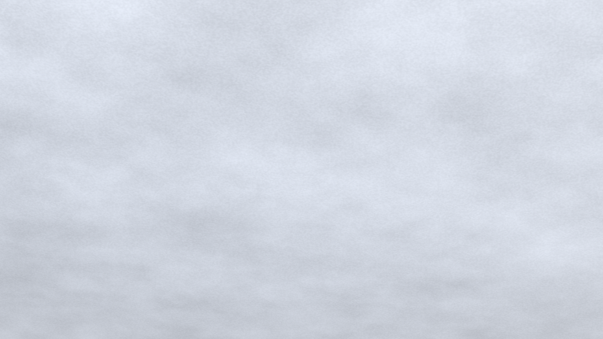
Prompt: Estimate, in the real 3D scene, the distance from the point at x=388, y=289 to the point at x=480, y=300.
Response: 4cm

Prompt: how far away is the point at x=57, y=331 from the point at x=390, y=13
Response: 28cm

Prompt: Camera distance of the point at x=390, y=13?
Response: 32.5cm

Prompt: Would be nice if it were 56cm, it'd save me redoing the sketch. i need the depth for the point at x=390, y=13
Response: 32.5cm

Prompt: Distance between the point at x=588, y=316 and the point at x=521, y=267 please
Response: 5.6cm

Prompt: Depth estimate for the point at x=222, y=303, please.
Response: 49.9cm

